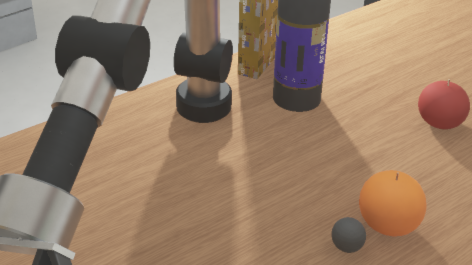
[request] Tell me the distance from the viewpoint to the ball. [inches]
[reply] I'd say 29.6 in.
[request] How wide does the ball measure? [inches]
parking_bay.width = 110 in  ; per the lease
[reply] I'd put it at 1.5 in.
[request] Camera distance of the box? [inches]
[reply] Depth: 40.8 in.
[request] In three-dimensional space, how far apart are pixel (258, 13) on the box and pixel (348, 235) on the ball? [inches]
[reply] Somewhere around 15.7 in.
